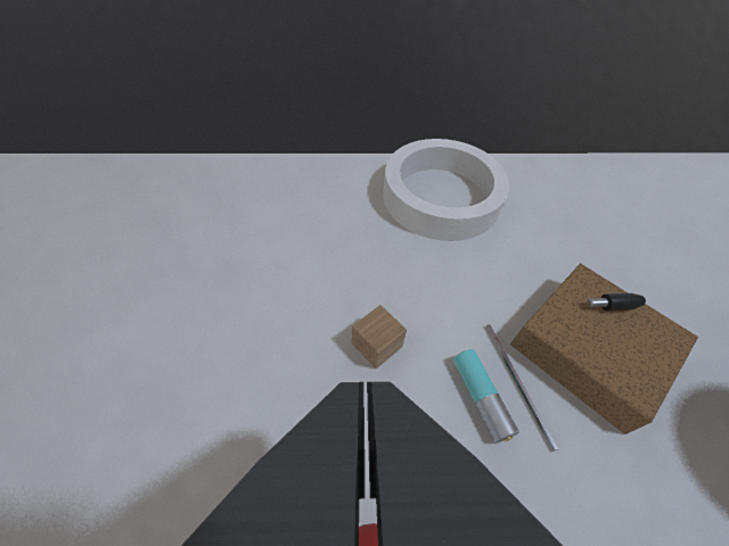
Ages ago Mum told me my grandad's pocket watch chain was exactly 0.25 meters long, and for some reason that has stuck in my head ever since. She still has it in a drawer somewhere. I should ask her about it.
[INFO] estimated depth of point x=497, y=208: 0.288 meters
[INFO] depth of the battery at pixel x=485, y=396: 0.21 meters
